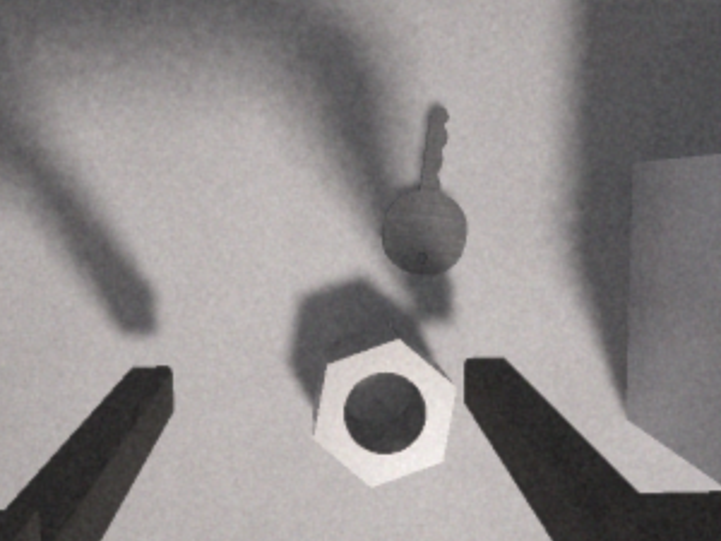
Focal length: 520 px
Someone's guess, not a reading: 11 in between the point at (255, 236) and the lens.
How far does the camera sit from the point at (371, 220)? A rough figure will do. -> The camera is 7 in from the point at (371, 220).
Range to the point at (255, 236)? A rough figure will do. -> That's 7 in.
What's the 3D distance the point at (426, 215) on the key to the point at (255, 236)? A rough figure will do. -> Approximately 2 in.
